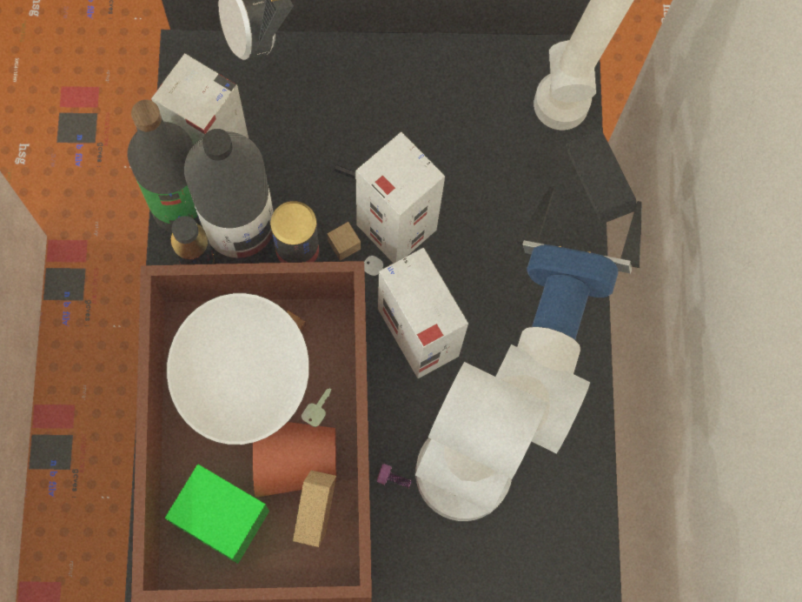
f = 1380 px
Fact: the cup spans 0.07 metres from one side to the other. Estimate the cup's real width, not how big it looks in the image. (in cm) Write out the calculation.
Physical size ≈ 7.0 cm (from the question)
Answer: 7.0 cm
